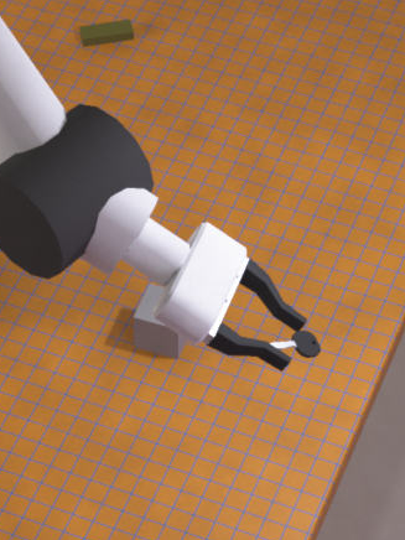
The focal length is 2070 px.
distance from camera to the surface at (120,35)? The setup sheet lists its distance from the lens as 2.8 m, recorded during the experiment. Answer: 2.8 m
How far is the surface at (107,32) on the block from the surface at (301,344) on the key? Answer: Approximately 0.88 m
